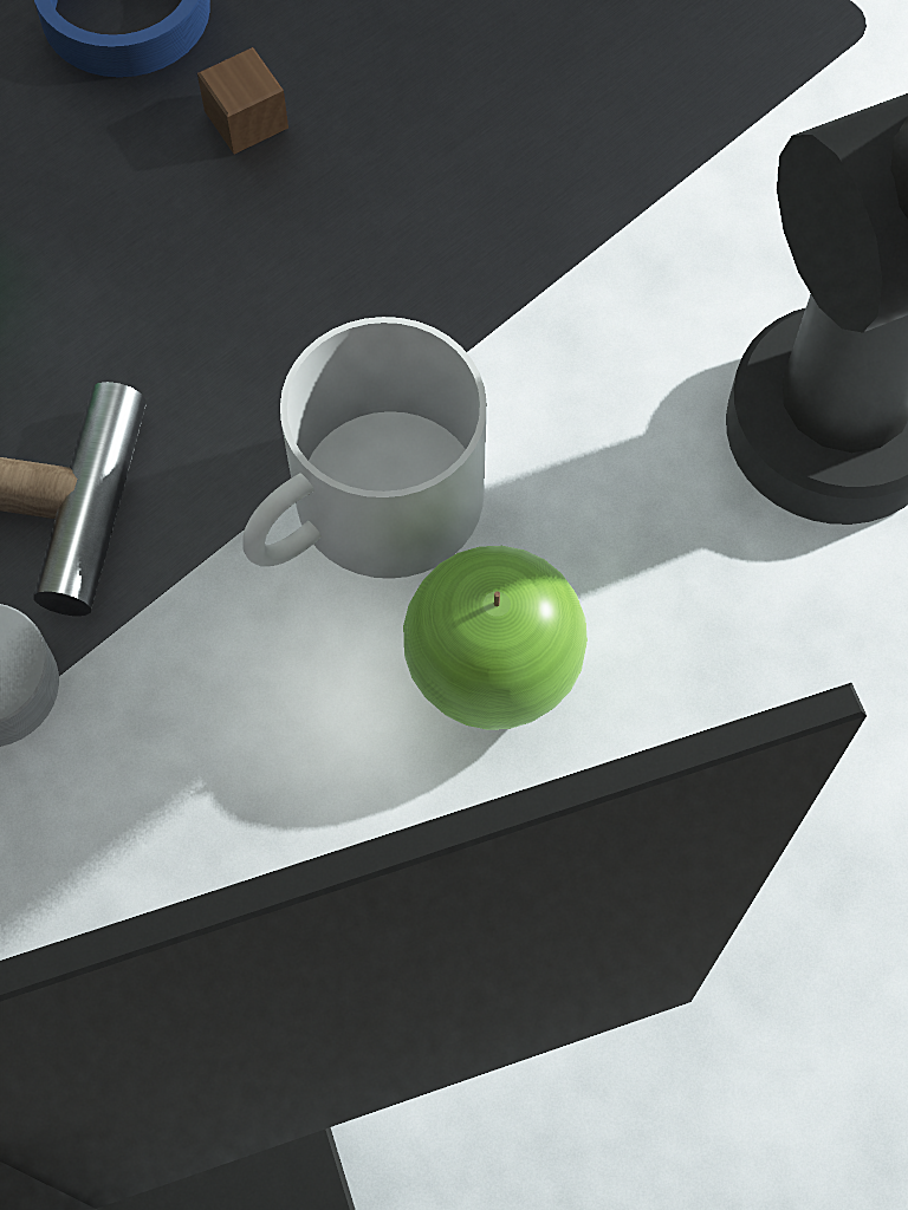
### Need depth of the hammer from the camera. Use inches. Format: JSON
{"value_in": 32.8}

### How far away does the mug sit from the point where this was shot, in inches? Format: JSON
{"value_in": 34.3}

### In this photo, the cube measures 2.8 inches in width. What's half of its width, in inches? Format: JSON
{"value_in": 1.4}

